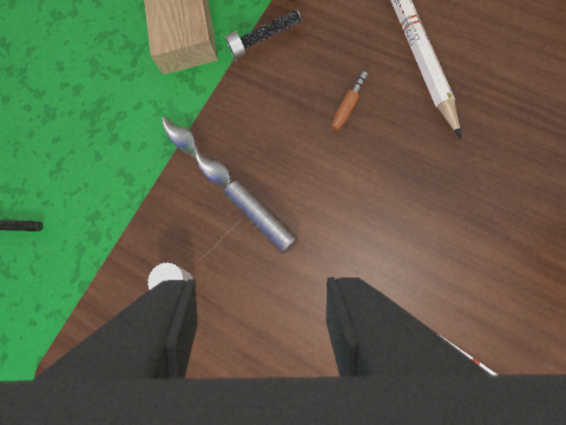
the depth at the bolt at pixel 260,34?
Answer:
The range from the camera to the bolt at pixel 260,34 is 28.2 cm.
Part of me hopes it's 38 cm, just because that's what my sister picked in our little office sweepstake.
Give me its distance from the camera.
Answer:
Along the camera's viewing axis, the bolt at pixel 260,34 is 28.2 cm out.
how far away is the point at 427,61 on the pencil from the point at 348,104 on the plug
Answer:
Taking depth into account, the point at 348,104 on the plug and the point at 427,61 on the pencil are 4.5 cm apart.
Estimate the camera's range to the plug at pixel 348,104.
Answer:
The plug at pixel 348,104 sits 26.6 cm from the camera.
